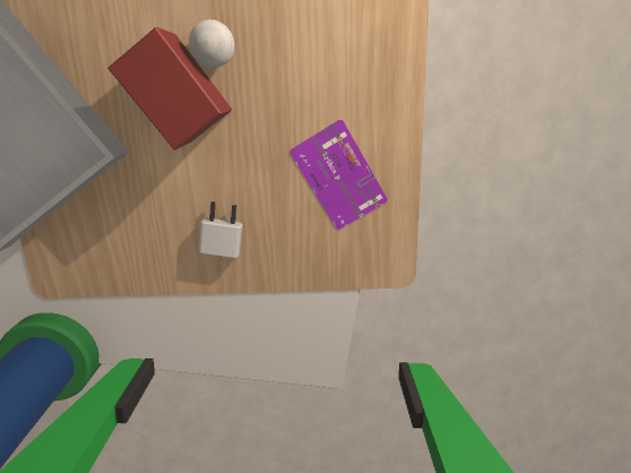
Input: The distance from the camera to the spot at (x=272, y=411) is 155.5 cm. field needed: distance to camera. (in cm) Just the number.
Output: 155.5
